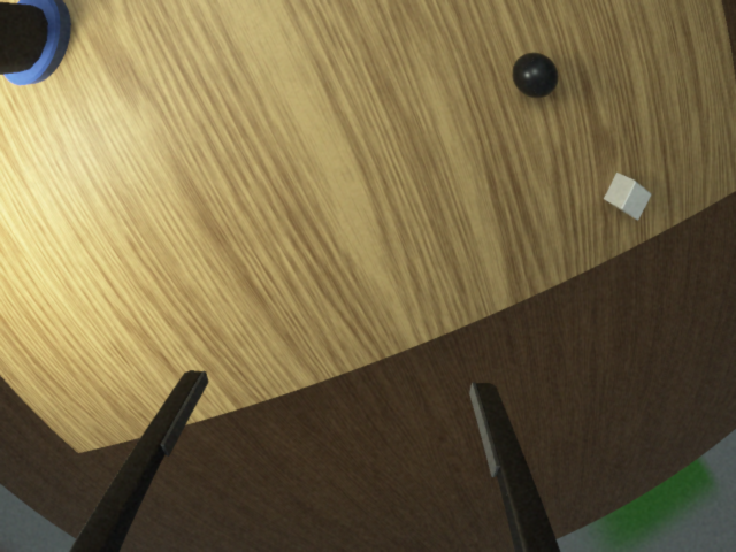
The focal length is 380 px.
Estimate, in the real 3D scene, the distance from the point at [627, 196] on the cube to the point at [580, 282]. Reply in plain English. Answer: From the point at [627, 196] on the cube to the point at [580, 282] it is 1.226 m.
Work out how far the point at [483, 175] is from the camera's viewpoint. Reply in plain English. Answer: The point at [483, 175] sits 0.321 m from the camera.
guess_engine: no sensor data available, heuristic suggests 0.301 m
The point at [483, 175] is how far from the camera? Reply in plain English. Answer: The camera depth at the point at [483, 175] is 0.321 m.
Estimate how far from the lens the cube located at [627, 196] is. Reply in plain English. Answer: The distance between the lens and the cube located at [627, 196] is 0.307 m.
